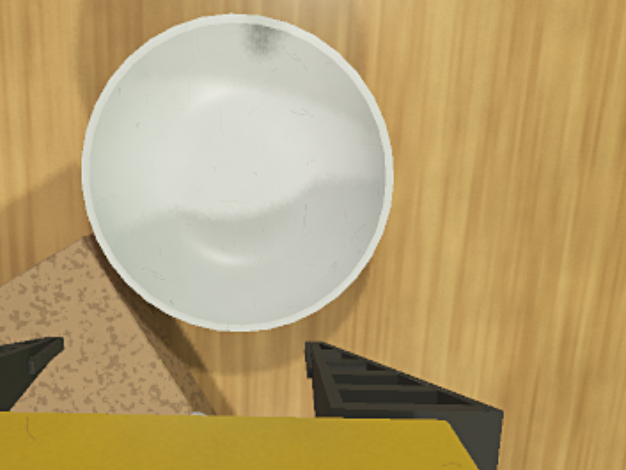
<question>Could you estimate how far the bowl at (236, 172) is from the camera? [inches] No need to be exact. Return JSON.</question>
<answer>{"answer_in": 9}</answer>
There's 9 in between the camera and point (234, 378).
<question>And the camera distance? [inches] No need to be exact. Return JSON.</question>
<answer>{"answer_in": 9}</answer>
